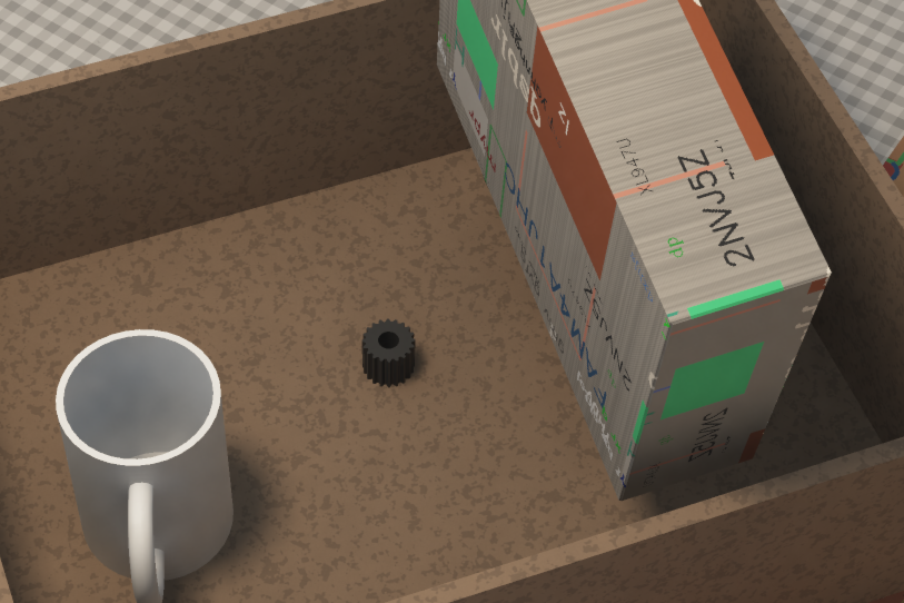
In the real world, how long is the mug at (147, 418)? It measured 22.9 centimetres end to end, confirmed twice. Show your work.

Physical size = 22.9 cm (as stated)
Answer: 22.9 cm
